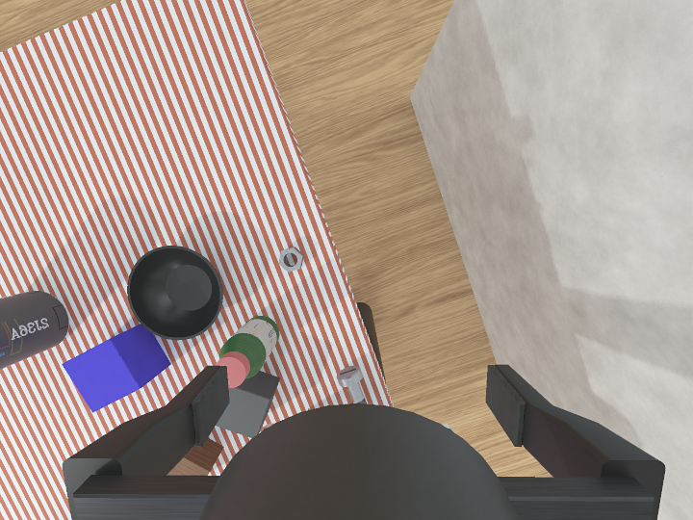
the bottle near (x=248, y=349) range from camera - 329 millimetres
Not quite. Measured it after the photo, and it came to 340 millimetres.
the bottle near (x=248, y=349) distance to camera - 340 millimetres
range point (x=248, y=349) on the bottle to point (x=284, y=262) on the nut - 111 millimetres
